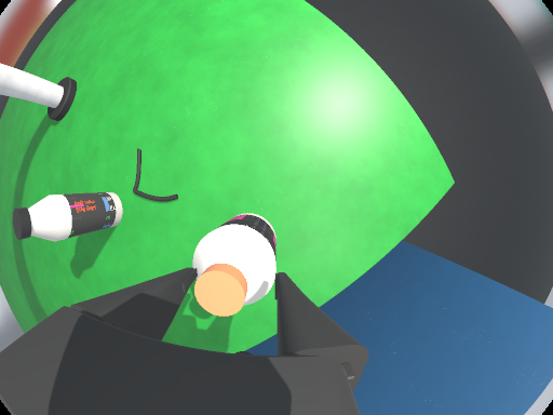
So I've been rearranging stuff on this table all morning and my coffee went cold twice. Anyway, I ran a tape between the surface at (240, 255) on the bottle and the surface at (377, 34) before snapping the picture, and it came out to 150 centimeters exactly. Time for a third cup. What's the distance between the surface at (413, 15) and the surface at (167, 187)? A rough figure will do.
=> around 195 centimeters
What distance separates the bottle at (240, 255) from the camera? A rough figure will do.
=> around 13 centimeters
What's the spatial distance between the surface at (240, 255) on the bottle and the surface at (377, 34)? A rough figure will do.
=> 150 centimeters
